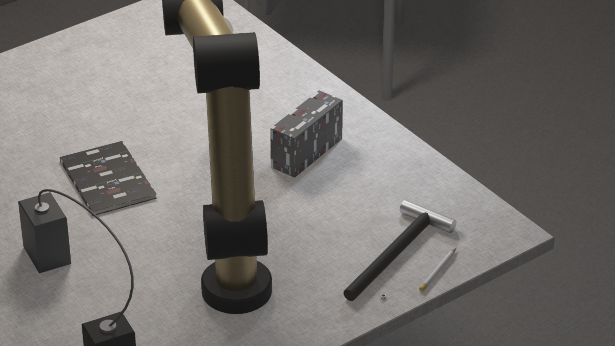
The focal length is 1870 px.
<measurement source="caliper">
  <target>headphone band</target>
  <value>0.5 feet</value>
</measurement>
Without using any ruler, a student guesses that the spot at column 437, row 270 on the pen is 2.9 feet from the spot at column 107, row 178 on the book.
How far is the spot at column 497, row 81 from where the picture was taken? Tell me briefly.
Estimated at 16.6 feet.
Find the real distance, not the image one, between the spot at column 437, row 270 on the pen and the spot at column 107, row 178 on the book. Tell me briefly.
Estimated: 2.2 feet.
